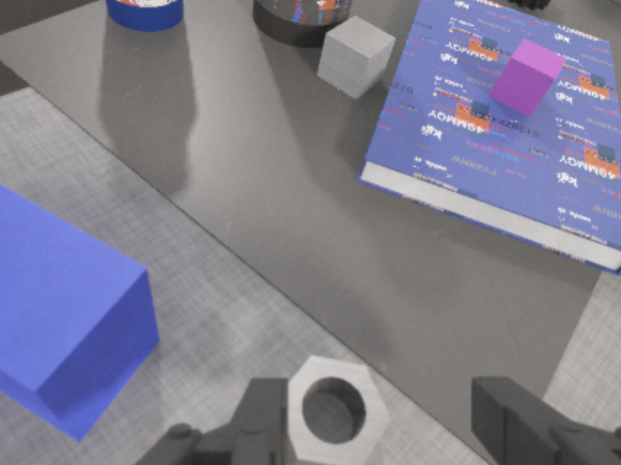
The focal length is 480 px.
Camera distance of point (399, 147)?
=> about 0.228 meters
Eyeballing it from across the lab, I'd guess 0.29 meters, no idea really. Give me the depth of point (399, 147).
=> about 0.228 meters
